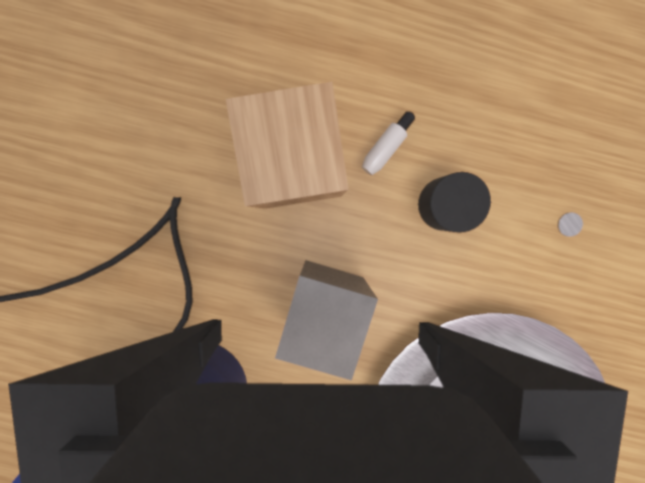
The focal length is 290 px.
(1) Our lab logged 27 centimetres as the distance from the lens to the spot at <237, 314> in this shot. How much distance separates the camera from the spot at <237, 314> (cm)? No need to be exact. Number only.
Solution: 27
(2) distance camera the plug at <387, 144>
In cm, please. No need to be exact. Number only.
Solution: 24
